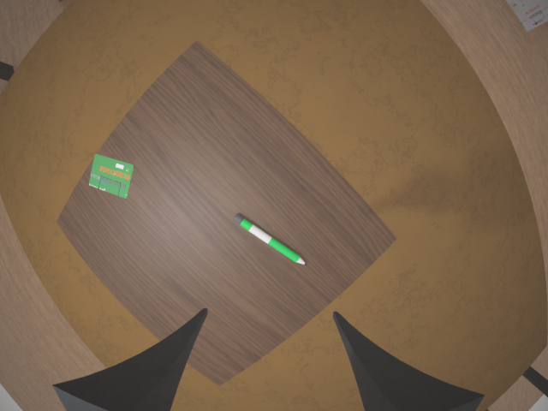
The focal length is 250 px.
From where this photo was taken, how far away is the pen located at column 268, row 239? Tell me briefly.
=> The distance from the camera to the pen located at column 268, row 239 is 0.34 m.
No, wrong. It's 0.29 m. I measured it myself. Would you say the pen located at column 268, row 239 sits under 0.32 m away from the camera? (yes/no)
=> Yes
